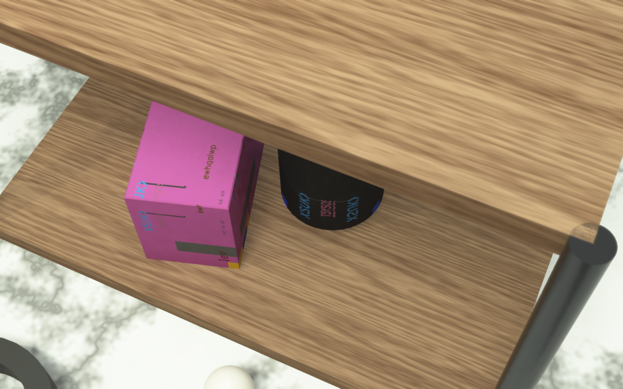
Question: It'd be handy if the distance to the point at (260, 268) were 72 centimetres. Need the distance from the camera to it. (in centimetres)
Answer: ~56 centimetres

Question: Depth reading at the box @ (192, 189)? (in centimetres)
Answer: ~50 centimetres

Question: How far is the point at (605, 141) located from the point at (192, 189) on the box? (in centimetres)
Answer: ~25 centimetres

